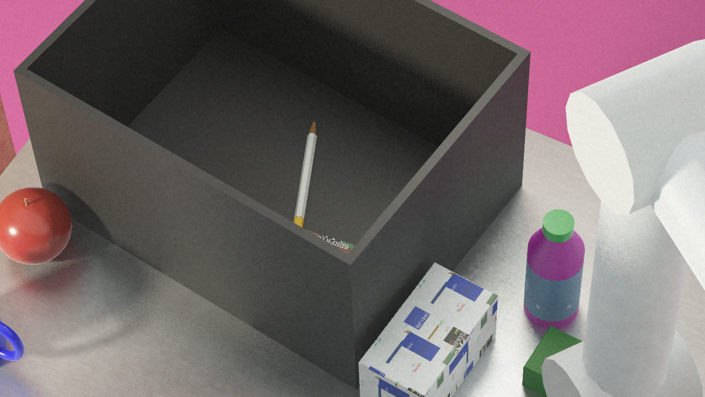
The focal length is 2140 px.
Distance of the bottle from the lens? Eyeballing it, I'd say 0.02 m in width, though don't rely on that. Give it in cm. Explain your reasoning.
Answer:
True size ≈ 5.4 cm
Edges: (526, 266), (582, 272)
Size in pixels = √((582 − 526)² + (272 − 266)²) = 56 px
Depth = focal length × true size / size in pixels = 2140 × 5.4 / 56 = 206.4 cm
